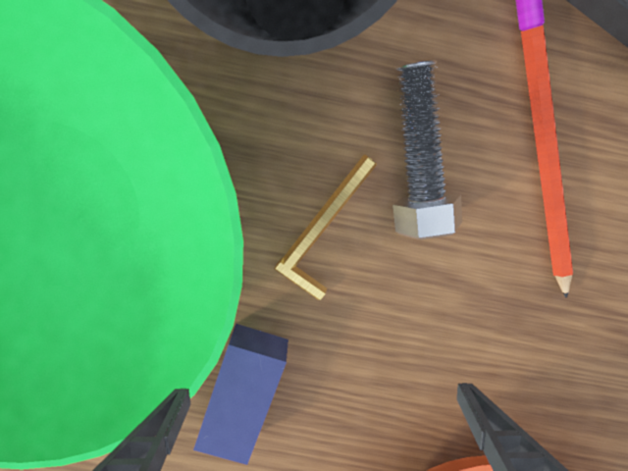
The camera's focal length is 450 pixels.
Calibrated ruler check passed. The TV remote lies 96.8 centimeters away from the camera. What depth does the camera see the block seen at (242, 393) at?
Roughly 20.8 centimeters.
